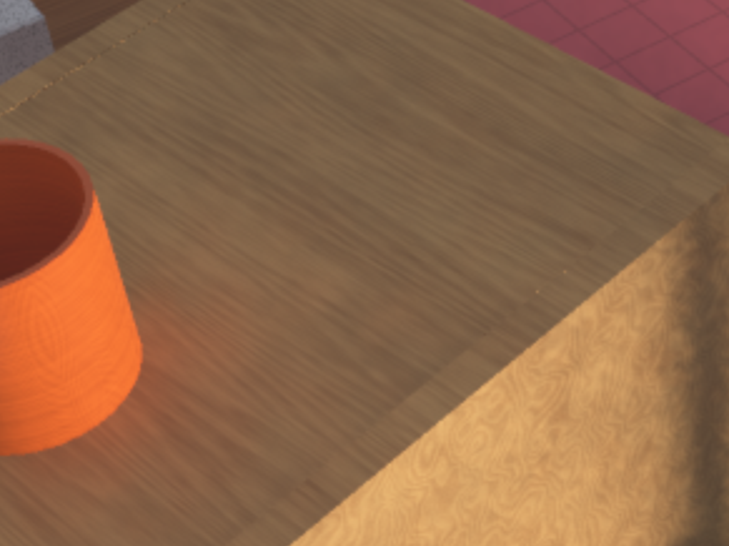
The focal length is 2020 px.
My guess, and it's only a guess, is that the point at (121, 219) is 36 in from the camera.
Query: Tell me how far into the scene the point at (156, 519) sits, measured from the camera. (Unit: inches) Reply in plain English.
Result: Estimated at 27.2 in.
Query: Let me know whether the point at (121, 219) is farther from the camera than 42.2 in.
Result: No.
